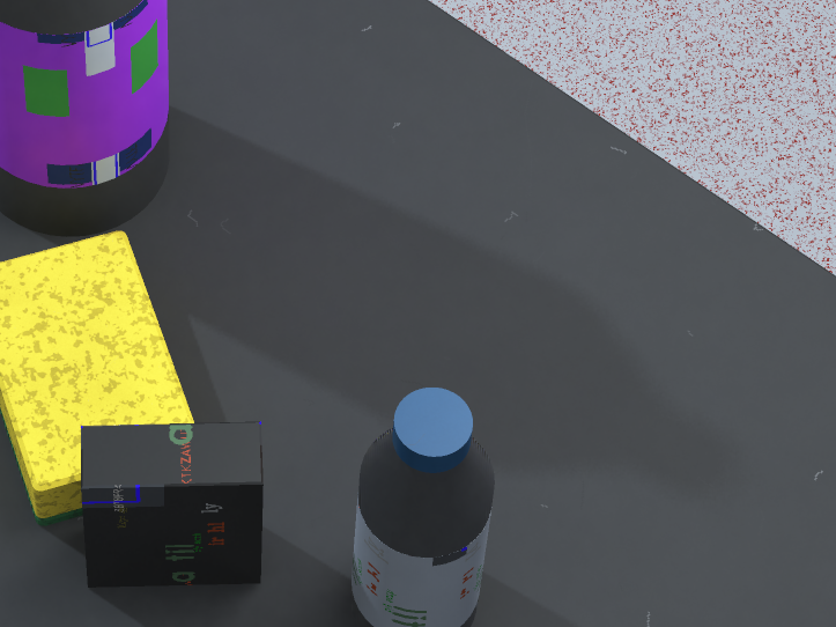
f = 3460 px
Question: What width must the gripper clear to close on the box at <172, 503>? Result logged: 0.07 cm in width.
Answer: Roughly 0.07 m. The 0.07 cm figure must have the wrong number or unit.

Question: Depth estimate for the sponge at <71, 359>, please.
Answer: 1.46 m

